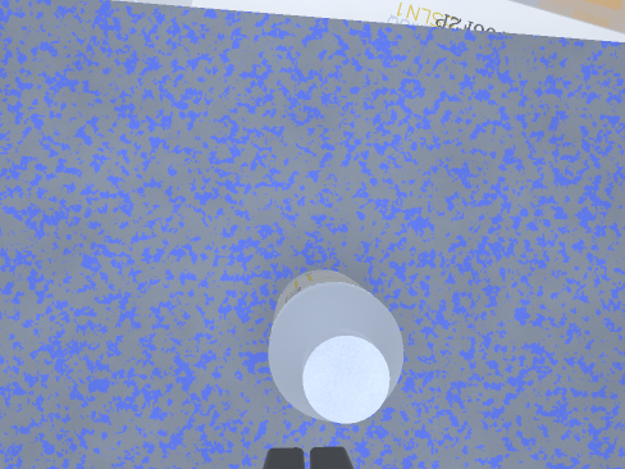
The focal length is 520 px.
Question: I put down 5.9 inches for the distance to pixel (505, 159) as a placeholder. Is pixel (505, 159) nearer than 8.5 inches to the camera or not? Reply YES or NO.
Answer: NO

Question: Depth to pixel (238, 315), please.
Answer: Close to 12.1 inches.

